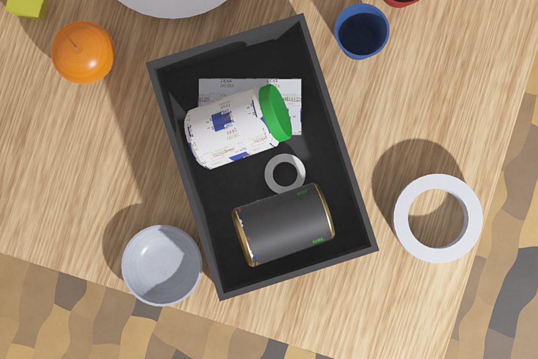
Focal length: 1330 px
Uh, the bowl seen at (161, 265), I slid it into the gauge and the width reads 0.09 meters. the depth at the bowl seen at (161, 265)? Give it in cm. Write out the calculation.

True size = 9.0 cm (your figure)
Edge pixels: (133, 294), (190, 236)
Size in the image = sqrt((190 - 133)**2 + (294 - 236)**2) = 81 px
Distance = focal length * true size / size in the image = 1330 * 9.0 / 81 = 147.8 cm
